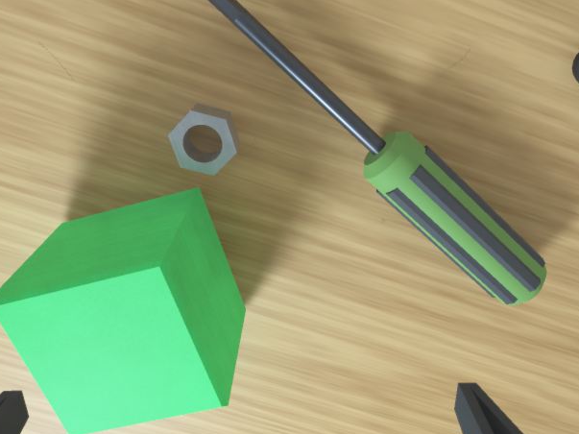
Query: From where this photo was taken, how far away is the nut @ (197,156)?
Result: 177 mm
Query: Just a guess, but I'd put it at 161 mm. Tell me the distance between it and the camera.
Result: 177 mm
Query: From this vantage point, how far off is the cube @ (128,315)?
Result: 148 mm
